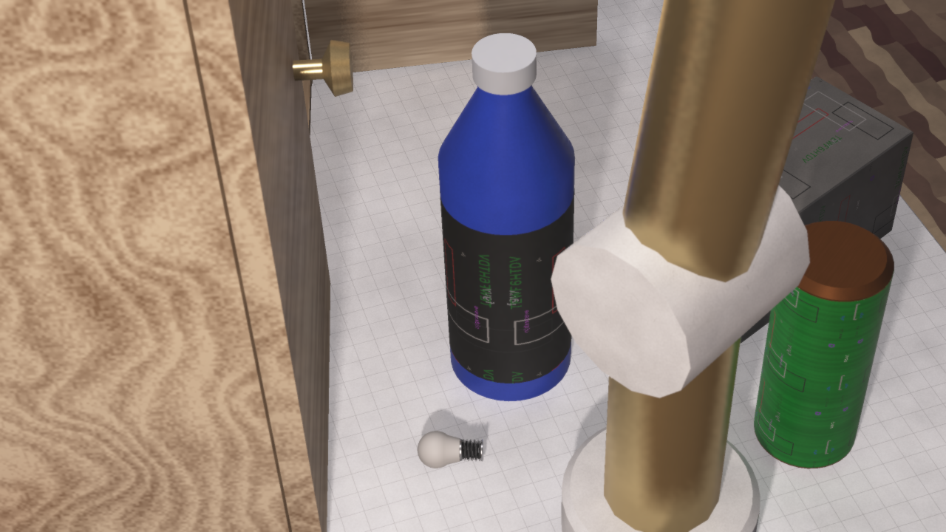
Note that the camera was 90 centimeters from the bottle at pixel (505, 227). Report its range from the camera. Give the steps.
Distance from the camera ≈ 90.0 cm (from the question)
So the depth is 90.0 cm.
